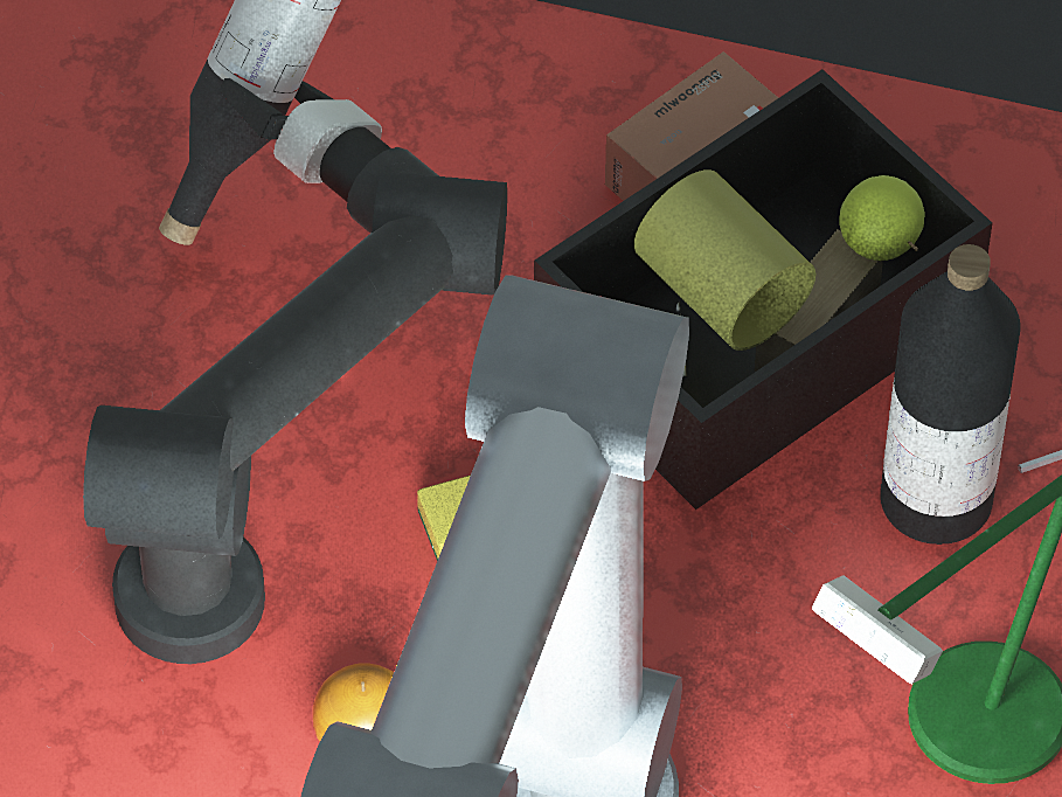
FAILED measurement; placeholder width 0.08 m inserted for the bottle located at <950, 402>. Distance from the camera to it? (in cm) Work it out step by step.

Physical size: about 8.7 cm
Edge pixels: (892, 386), (1008, 401)
Size in pixels = sqrt((1008 - 892)^2 + (401 - 386)^2) = 117 px
Focal length: about 4620 px
Depth = focal length * physical size / size in pixels = 4620 * 8.7 / 117 = 343.5 cm
